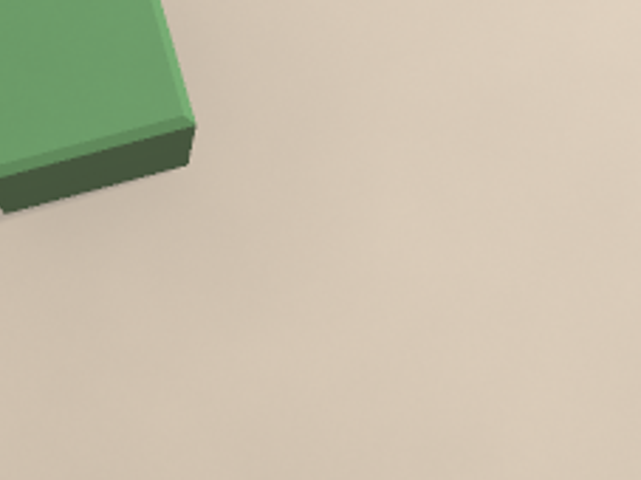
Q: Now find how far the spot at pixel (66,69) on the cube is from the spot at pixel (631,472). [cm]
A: 10.9cm
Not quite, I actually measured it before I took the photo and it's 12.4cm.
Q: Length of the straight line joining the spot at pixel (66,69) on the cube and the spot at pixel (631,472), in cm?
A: 12.4cm
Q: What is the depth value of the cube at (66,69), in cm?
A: 17cm
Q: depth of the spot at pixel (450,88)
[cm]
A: 21.7cm
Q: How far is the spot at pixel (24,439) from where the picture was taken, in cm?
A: 19.6cm
